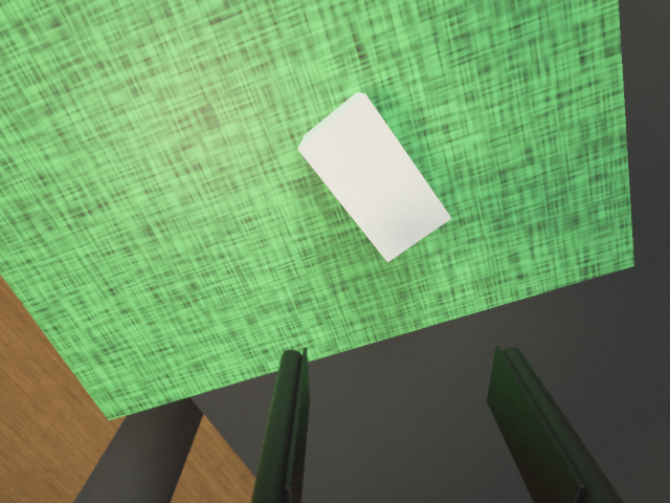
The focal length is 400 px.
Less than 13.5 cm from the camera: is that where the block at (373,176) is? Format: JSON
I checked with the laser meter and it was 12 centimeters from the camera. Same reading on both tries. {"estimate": true}
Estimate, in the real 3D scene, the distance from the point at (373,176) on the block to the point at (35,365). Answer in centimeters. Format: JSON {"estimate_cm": 106.2}
